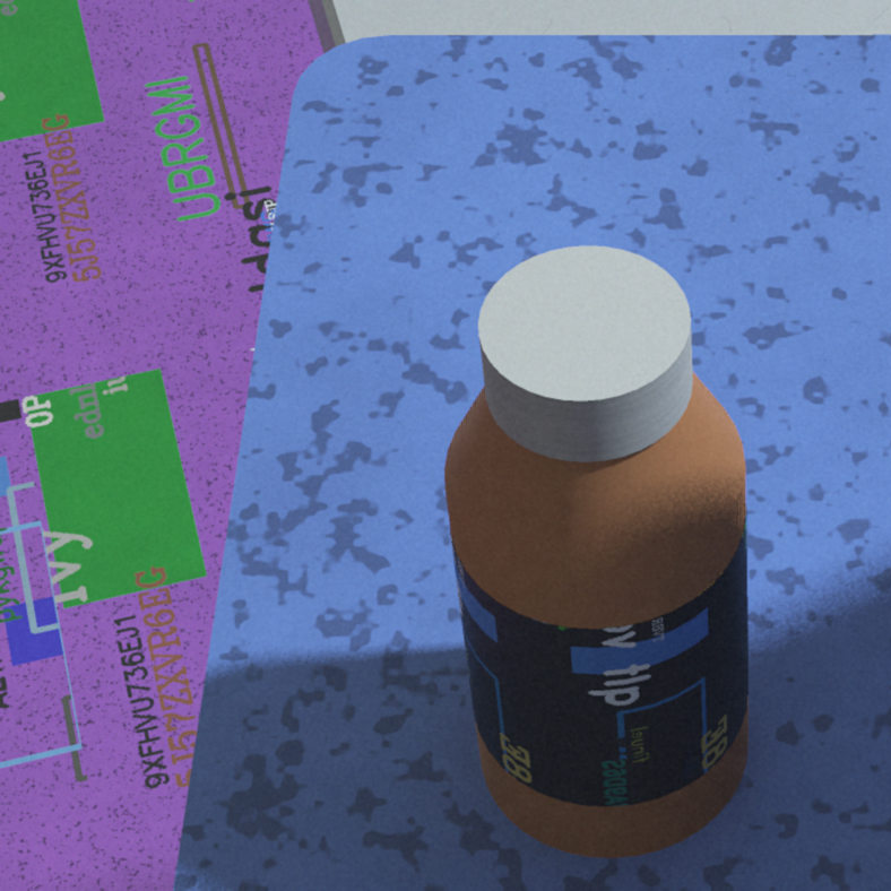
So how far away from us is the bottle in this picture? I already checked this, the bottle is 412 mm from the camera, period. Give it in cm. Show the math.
Depth = 41.2 cm (from the question)
No estimate is needed, so the answer is 41.2 cm.
